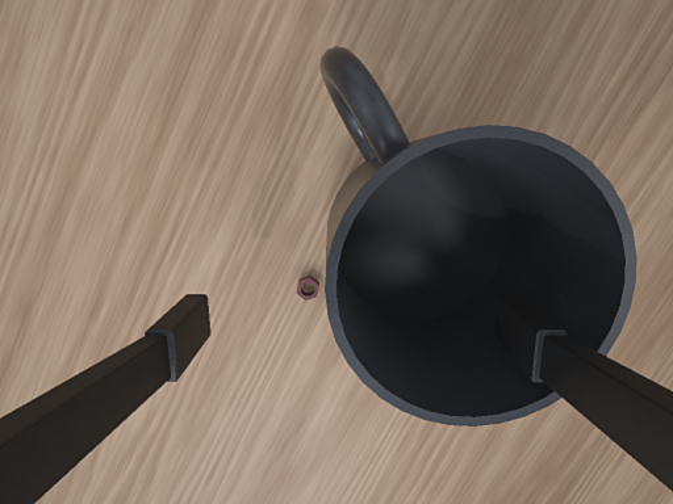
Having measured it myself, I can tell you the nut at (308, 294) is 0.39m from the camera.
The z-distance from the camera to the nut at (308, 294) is 0.39m.
